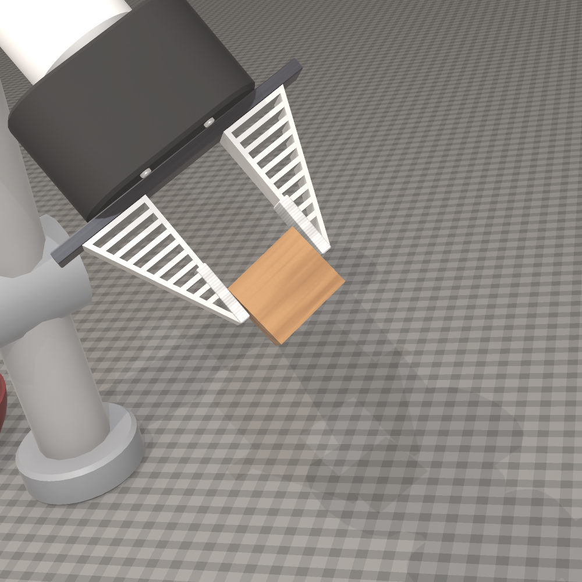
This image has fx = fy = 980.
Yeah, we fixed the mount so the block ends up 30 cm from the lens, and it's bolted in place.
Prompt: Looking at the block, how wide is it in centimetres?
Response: 3 cm

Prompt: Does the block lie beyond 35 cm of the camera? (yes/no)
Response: no

